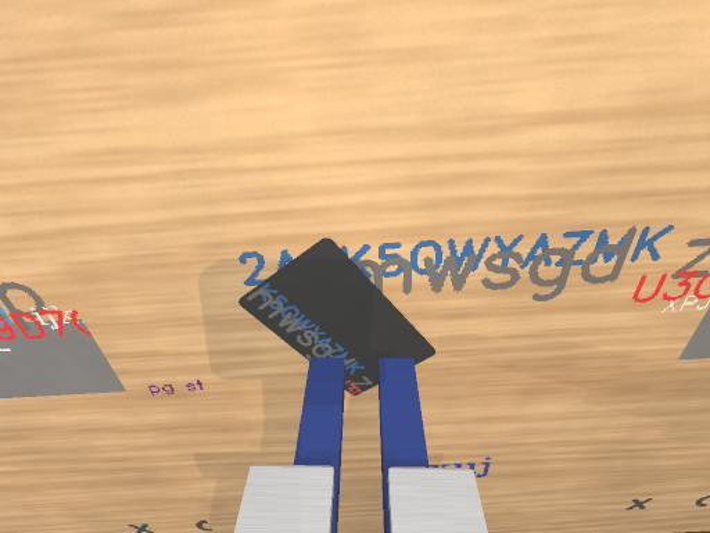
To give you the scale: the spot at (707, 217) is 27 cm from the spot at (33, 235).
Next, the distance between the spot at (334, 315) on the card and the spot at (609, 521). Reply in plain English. In the real scene, the spot at (334, 315) on the card and the spot at (609, 521) are separated by 30.8 cm, point to point.
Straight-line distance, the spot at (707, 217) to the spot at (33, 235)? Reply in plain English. The direct distance between the spot at (707, 217) and the spot at (33, 235) works out to 27 cm.
